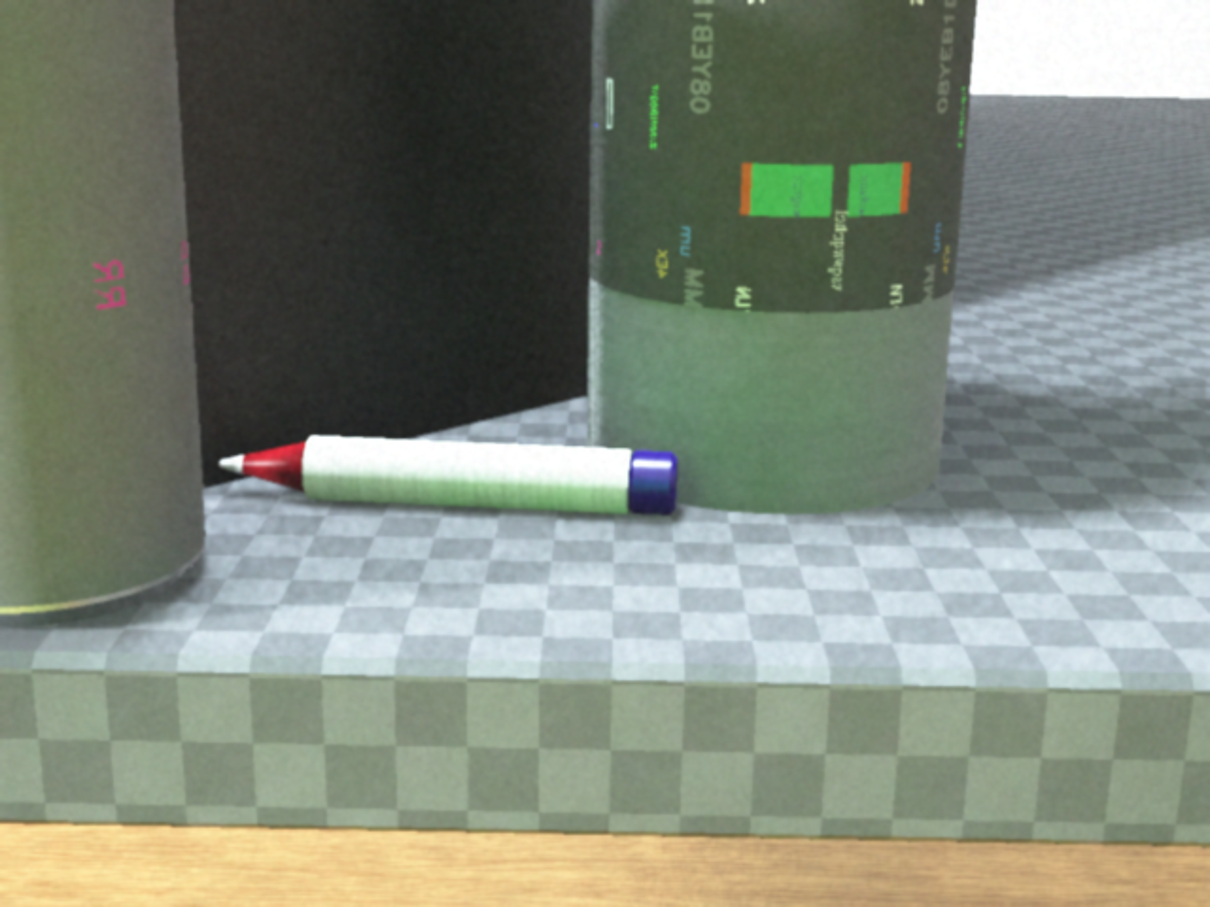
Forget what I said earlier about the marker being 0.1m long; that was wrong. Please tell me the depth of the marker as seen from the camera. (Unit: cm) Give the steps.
True span ≈ 9.0 cm
Edges: (222, 463), (675, 484)
Span in pixels = sqrt((675 - 222)^2 + (484 - 463)^2) = 453 px
Focal length ≈ 1580 px
Depth = focal length * true span / span in pixels = 1580 * 9.0 / 453 = 31.4 cm
